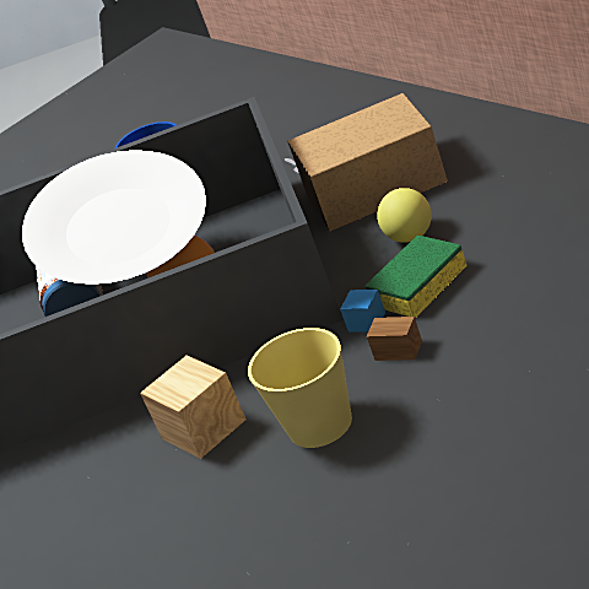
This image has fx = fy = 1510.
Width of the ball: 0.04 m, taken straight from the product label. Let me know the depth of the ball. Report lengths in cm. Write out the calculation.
Actual size = 4.0 cm, as given
Endpoints: (380, 226), (427, 203)
Size in the image = sqrt((427 - 380)^2 + (226 - 203)^2) = 52 px
Depth = focal length * actual size / size in the image = 1510 * 4.0 / 52 = 116.2 cm
